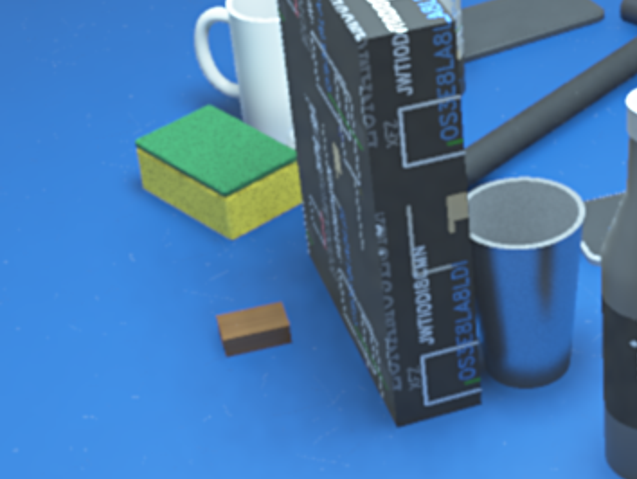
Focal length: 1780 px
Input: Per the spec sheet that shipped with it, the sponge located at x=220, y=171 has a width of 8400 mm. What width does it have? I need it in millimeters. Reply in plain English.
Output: It looks closer to 75 mm, so I'd double-check that 8400 mm.
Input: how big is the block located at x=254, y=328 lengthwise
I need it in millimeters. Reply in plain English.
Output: Roughly 42 mm at its longest.
